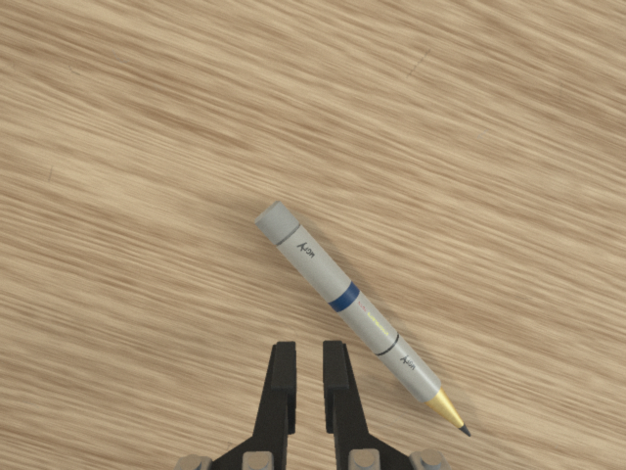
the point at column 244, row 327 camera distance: 0.156 meters
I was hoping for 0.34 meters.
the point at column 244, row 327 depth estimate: 0.156 meters
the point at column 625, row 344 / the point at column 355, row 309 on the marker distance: 0.112 meters
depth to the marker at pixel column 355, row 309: 0.142 meters
